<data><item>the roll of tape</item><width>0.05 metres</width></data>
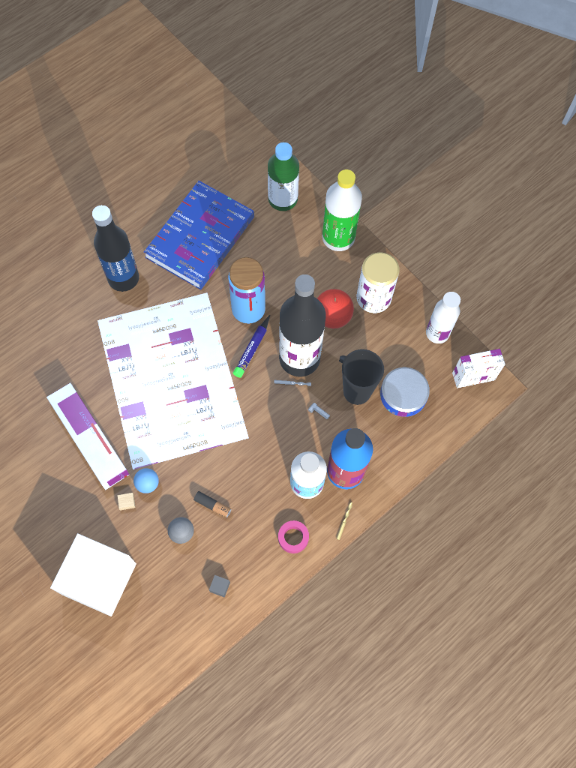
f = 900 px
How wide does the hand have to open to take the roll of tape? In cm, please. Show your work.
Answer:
True size = 5.0 cm (your figure)
So the width is 5.0 cm.
